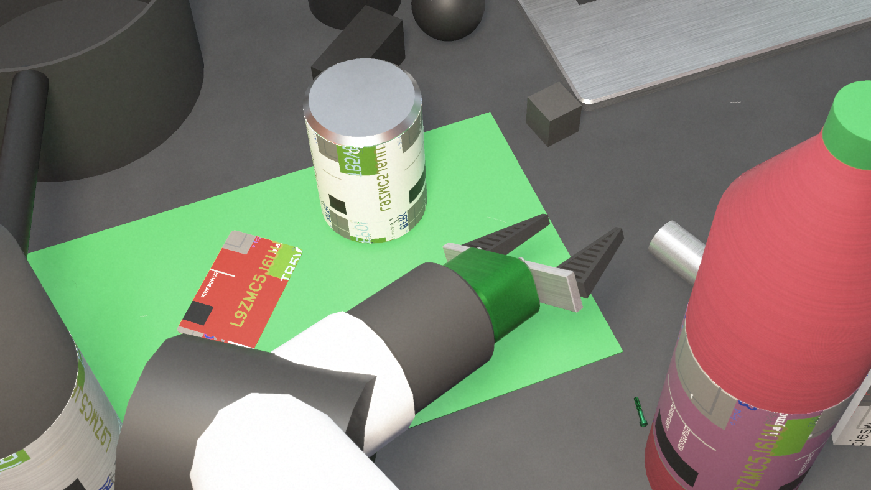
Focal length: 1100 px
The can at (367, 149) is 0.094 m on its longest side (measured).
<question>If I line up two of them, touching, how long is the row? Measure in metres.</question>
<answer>0.188</answer>
